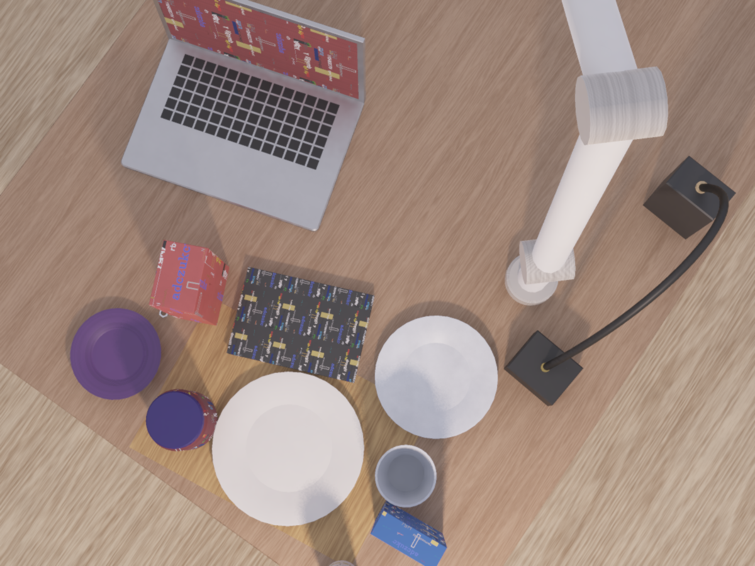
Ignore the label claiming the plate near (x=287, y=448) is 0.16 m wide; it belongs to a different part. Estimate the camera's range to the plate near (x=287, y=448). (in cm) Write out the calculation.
True size ≈ 22.8 cm
Endpoints: (234, 503), (342, 395)
Size in the image = √((342 − 234)² + (503 − 395)²) = 153 px
Focal length ≈ 1030 px
Depth = focal length × true size ÷ size in the image = 1030 × 22.8 ÷ 153 = 153.5 cm
